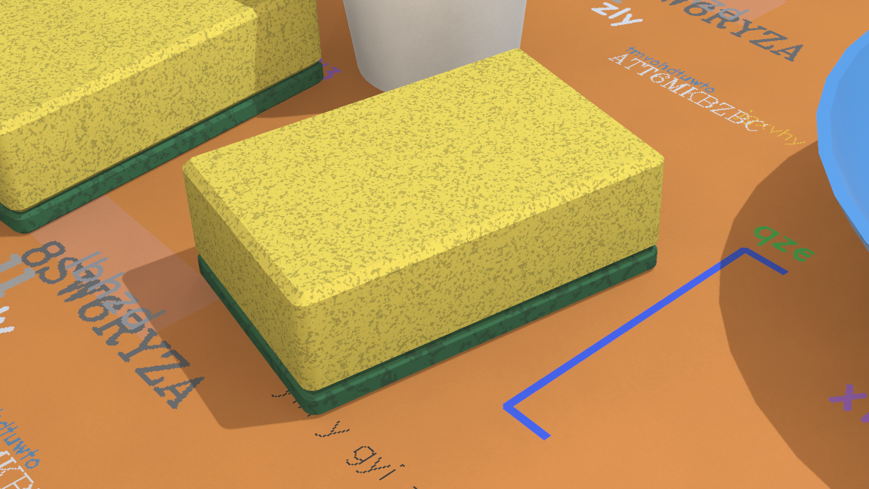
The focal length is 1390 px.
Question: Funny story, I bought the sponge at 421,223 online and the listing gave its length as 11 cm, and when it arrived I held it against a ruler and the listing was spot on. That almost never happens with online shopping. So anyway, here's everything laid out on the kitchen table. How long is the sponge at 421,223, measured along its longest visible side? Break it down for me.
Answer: Physical size = 11.0 cm (given)
There's nothing to calculate: the length is 11.0 cm.
